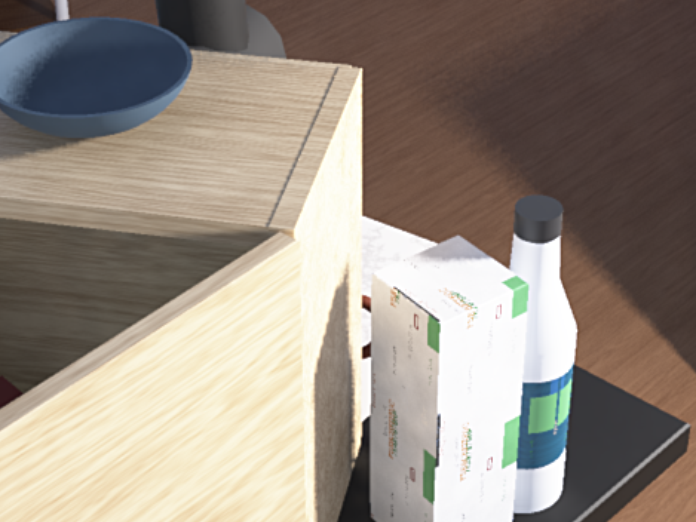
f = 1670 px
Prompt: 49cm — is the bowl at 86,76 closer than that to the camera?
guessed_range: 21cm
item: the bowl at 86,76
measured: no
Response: No.

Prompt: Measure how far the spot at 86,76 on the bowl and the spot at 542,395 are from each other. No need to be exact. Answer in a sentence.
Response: The distance is about 36cm.

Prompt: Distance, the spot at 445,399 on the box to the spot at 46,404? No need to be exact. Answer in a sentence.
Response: It comes to 32cm.

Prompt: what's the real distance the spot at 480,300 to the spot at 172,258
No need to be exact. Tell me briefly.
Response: About 25cm apart.

